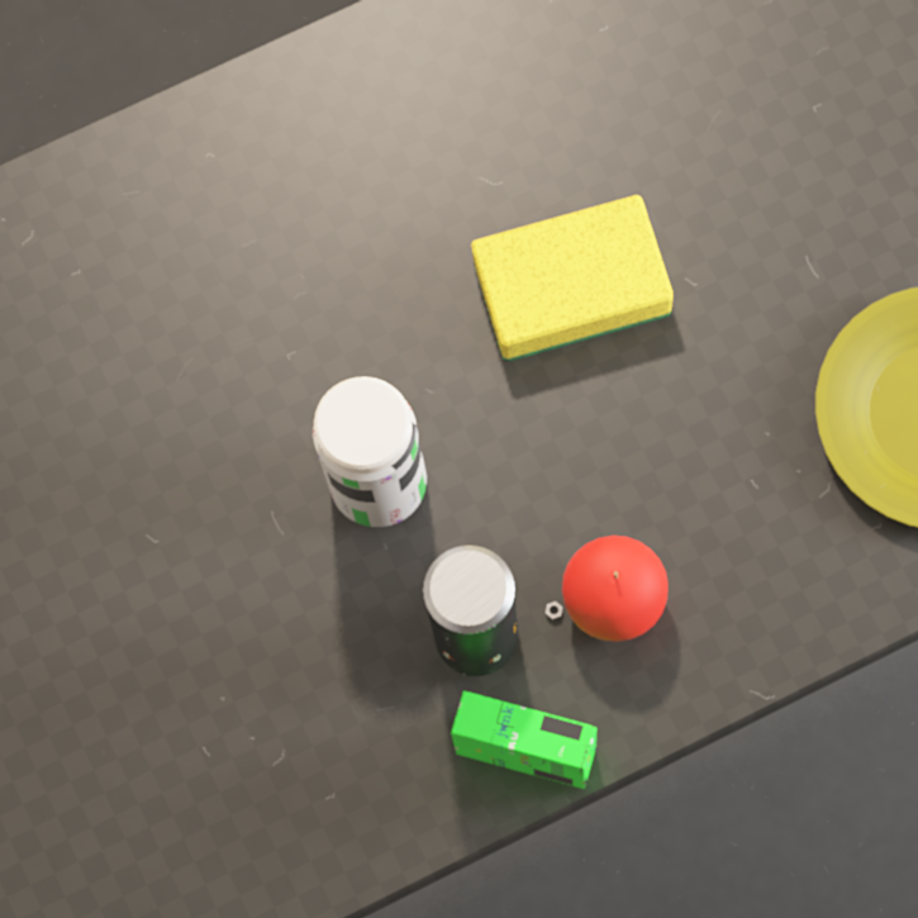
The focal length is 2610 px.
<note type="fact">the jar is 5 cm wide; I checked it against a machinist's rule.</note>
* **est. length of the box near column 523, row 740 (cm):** 7
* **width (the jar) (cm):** 5
